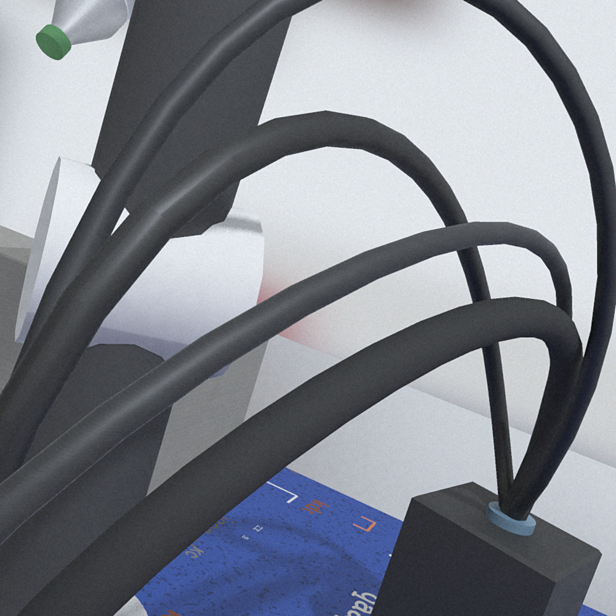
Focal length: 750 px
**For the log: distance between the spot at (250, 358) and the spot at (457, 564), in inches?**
It's about 61 inches.

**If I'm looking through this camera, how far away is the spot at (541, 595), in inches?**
Somewhere near 13 inches.

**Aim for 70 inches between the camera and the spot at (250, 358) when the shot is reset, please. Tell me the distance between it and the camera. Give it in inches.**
Its depth is about 74 inches.

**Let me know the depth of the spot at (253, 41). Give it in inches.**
8 inches.

